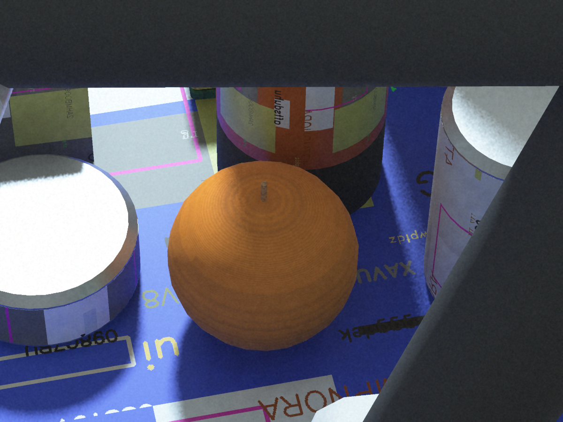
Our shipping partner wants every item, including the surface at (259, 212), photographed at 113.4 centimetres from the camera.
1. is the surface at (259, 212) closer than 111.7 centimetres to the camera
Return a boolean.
true
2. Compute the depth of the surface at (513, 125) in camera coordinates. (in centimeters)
around 80.9 centimetres
